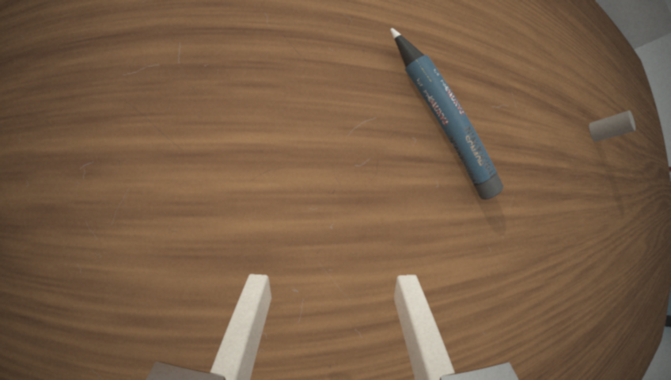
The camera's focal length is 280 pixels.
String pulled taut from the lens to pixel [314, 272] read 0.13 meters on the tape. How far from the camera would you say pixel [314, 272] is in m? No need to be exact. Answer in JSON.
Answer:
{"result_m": 0.13}
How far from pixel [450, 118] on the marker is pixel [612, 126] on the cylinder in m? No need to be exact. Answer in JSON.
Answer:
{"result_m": 0.25}
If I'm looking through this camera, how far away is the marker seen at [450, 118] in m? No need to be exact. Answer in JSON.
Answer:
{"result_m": 0.15}
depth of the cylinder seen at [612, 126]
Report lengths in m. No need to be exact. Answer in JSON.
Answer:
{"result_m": 0.2}
